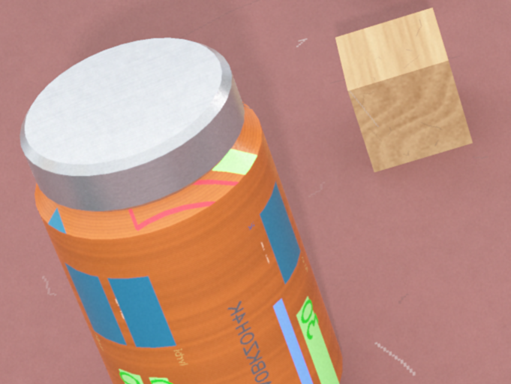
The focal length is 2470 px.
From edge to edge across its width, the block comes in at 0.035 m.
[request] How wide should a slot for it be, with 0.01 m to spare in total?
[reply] 0.045 m
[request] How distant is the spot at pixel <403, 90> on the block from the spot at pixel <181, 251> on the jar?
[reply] 0.163 m
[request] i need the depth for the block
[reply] 0.835 m
